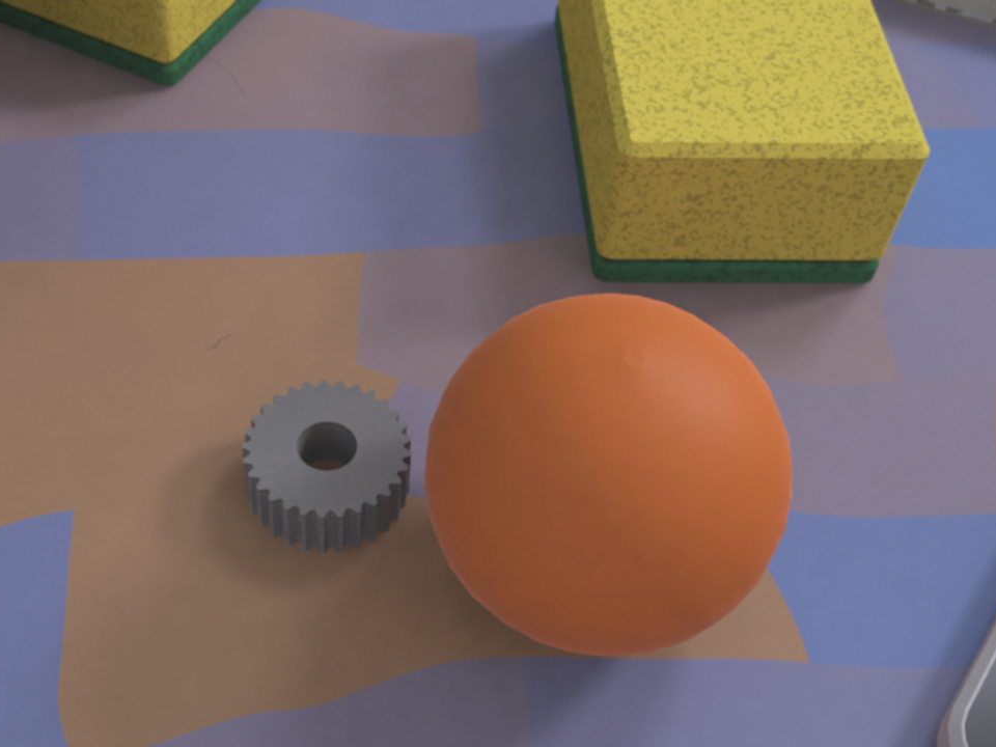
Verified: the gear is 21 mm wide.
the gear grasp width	21 mm.
